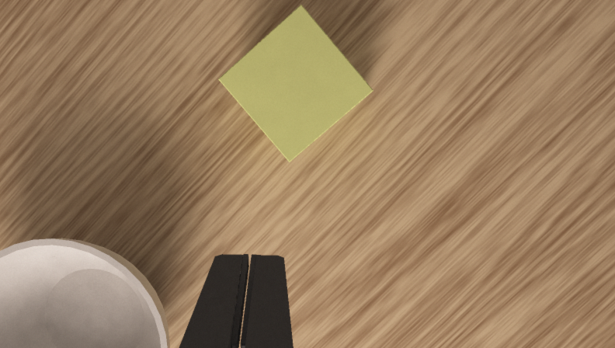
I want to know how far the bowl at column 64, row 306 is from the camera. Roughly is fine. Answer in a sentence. That's 26 centimeters.
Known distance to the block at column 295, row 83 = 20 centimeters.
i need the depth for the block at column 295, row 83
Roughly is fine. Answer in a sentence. You said it's 20 centimeters.
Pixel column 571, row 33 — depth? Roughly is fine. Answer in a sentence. That's 24 centimeters.
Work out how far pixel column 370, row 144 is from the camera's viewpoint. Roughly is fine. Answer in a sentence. It's 25 centimeters away.
